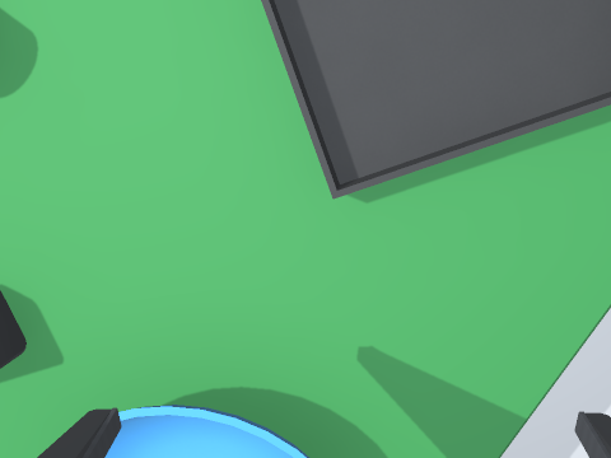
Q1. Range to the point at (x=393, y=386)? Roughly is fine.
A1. 18 cm

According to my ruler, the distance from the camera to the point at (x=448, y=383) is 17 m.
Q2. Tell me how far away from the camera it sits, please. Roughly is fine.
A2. I think there's been a mix-up: it looks like 17 cm, not 17 m.

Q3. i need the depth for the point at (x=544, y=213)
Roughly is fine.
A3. 15 cm

